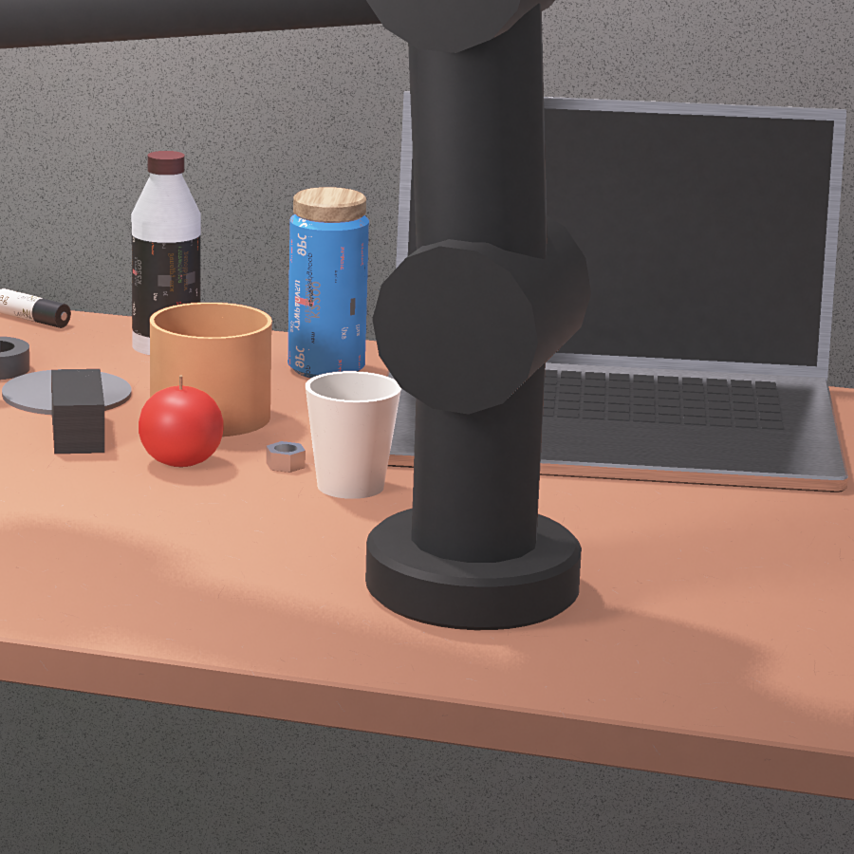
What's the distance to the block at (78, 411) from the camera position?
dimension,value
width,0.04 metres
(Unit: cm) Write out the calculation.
Physical size = 4.0 cm, as given
Endpoints: (52, 411), (104, 410)
Size in the image = sqrt((104 - 52)^2 + (411 - 410)^2) = 52 px
Focal length ≈ 2600 px
Distance from the camera = focal length * physical size / size in the image = 2600 * 4.0 / 52 = 200.0 cm
